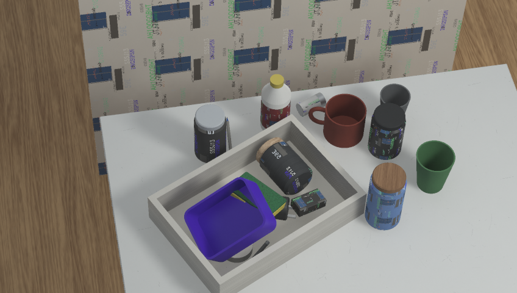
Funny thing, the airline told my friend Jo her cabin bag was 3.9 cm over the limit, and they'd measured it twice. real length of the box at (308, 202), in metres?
0.07m

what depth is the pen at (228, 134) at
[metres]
3.08m

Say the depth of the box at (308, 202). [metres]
2.91m

